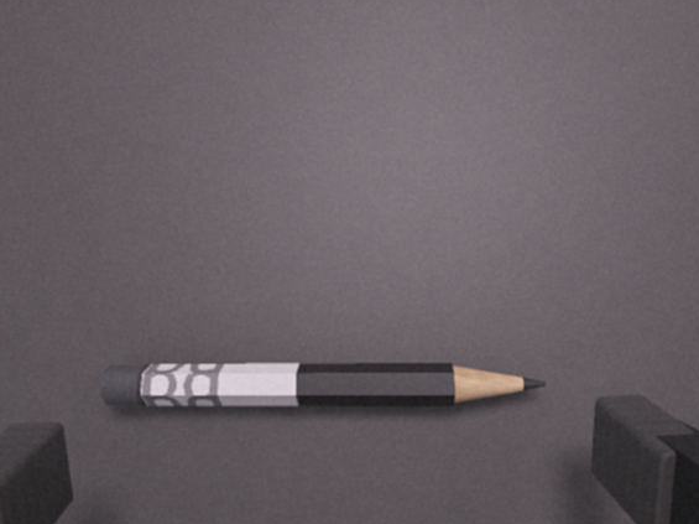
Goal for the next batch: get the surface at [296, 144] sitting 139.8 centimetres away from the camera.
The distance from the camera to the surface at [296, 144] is 14.8 centimetres.
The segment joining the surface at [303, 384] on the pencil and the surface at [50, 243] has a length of 8.3 centimetres.
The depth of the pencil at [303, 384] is 12.2 centimetres.
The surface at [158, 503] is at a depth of 12.7 centimetres.
